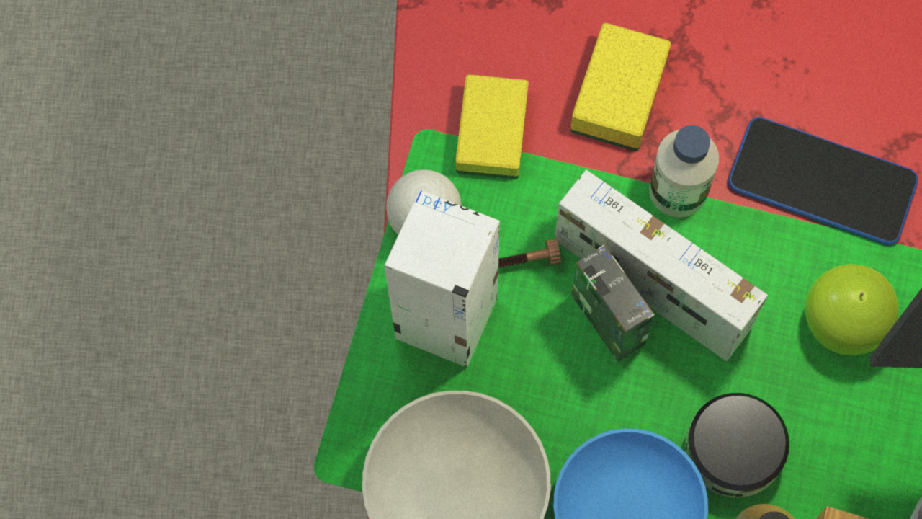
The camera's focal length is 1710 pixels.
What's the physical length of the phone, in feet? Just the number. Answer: 0.5
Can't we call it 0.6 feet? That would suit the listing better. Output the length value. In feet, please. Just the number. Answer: 0.5
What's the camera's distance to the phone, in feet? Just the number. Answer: 5.1
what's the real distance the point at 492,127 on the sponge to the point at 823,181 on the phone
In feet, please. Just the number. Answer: 1
